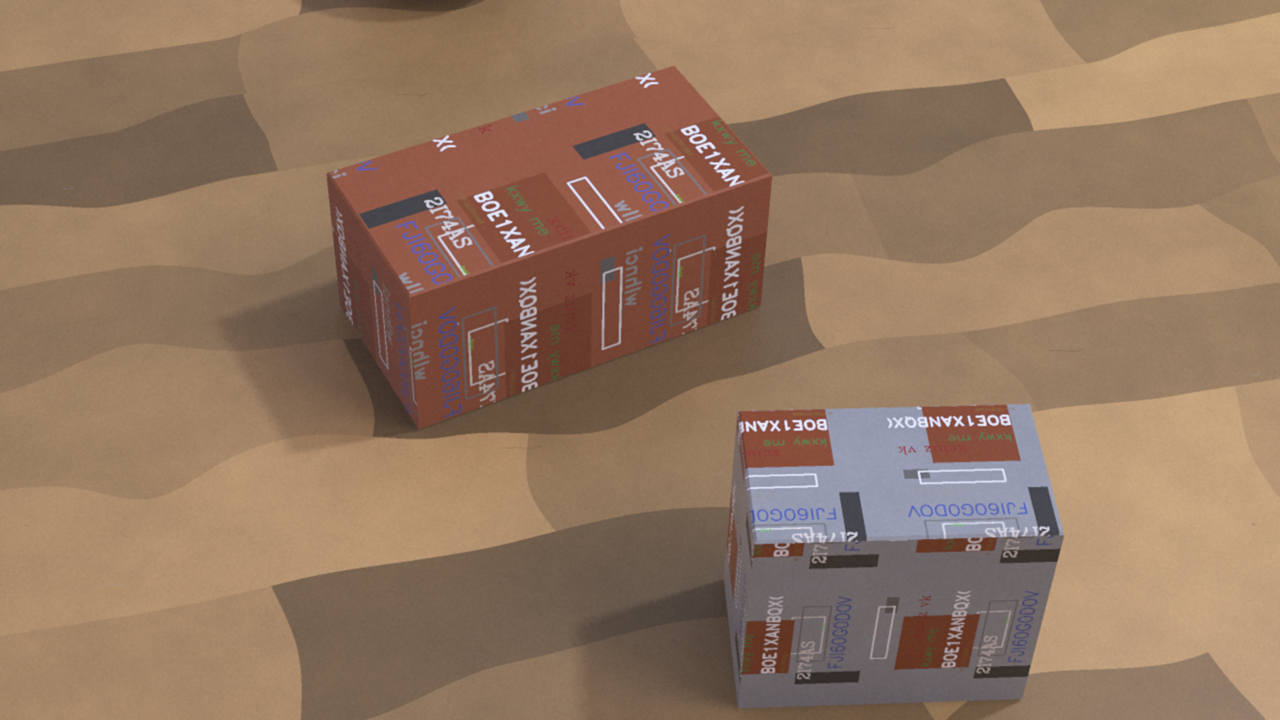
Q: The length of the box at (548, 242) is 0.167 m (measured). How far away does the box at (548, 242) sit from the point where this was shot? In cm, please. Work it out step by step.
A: Real size = 16.7 cm (from the question)
Edges: (344, 310), (766, 169)
Size in pixels = √((766 - 344)² + (310 - 169)²) = 445 px
Focal length ≈ 2100 px
Depth = focal length · real size / size in pixels = 2100 · 16.7 / 445 = 78.8 cm
